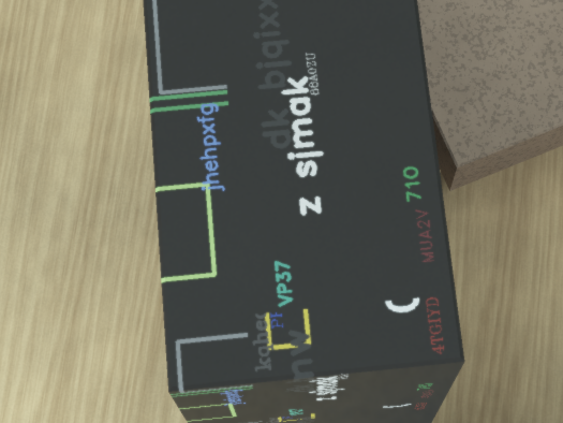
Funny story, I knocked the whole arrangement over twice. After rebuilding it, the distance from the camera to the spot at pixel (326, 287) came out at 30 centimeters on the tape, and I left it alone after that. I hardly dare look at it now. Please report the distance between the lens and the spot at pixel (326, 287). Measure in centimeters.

30

